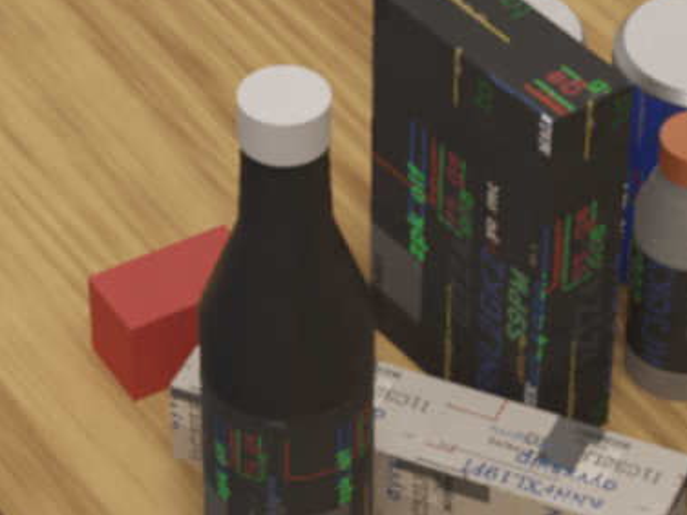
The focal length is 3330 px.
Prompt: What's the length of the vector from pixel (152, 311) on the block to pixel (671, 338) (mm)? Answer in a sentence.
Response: Taking depth into account, pixel (152, 311) on the block and pixel (671, 338) are 197 millimetres apart.

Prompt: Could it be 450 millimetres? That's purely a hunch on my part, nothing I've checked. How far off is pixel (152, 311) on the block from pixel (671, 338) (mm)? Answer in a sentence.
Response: The segment joining pixel (152, 311) on the block and pixel (671, 338) has a length of 197 millimetres.

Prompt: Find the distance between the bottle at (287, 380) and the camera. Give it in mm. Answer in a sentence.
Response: The bottle at (287, 380) sits 1100 millimetres from the camera.

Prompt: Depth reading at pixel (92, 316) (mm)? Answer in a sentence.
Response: In camera coordinates, pixel (92, 316) has a depth of 1291 millimetres.

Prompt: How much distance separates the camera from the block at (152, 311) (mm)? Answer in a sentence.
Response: The scene depth at the block at (152, 311) is 1265 millimetres.

